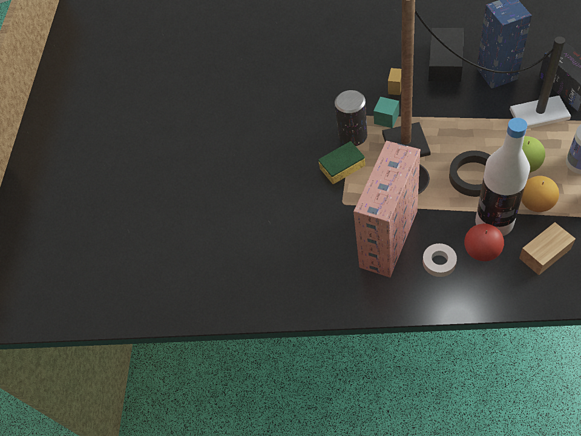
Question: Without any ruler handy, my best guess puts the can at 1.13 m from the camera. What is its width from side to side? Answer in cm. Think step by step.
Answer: Depth ≈ 138.5 cm
Edges: (337, 119), (366, 117)
Span in pixels = √((366 − 337)² + (119 − 117)²) = 29 px
Focal length ≈ 640 px
Real span = depth × span in pixels / focal length = 138.5 × 29 / 640 = 6.3 cm
